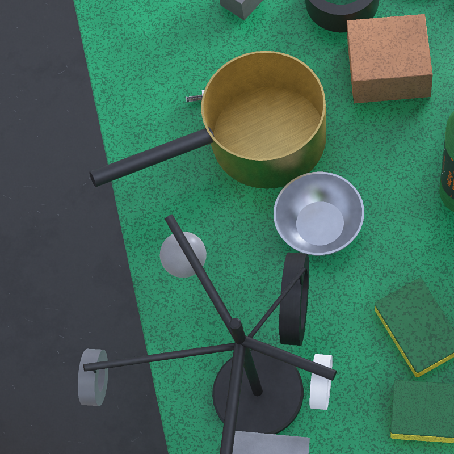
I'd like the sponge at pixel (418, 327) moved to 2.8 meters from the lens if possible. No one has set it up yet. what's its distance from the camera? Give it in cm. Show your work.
Real size: about 11.6 cm
Opposite edges: (396, 290), (441, 363)
Apparent size = sqrt((441 - 396)^2 + (363 - 290)^2) = 86 px
Focal length: about 1230 px
Distance from the camera = focal length * real size / apparent size = 1230 * 11.6 / 86 = 165.9 cm
